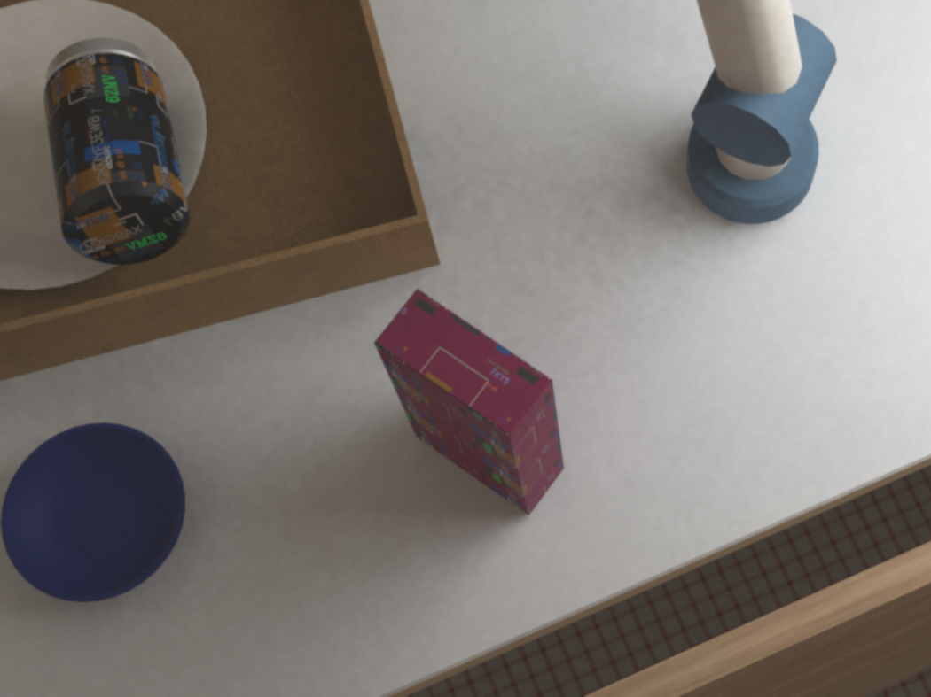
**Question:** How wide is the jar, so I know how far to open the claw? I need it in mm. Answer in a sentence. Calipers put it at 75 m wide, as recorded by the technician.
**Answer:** About 75 mm, going by the photo. Is 75 m a typo?

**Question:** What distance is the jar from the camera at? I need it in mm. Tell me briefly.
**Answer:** Looks like 989 mm.

